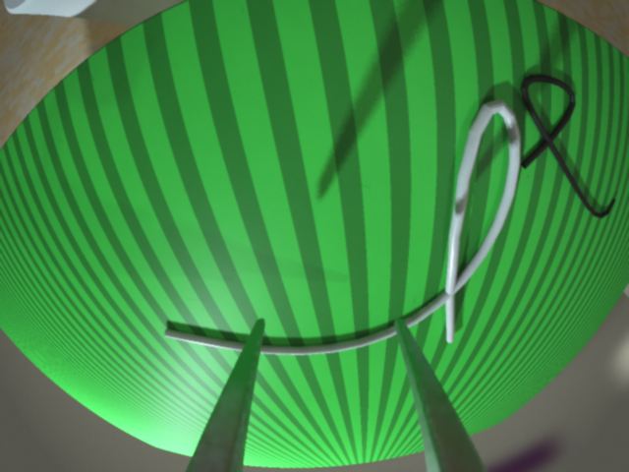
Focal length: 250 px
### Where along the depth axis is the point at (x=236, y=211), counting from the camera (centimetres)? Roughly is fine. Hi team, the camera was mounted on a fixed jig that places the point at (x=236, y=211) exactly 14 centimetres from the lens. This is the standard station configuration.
The answer is 14 centimetres.

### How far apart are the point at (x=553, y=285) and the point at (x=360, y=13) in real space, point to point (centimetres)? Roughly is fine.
32 centimetres

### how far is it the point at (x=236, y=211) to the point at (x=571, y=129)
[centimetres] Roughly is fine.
It comes to 25 centimetres.

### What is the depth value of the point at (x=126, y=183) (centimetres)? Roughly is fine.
It's 13 centimetres away.

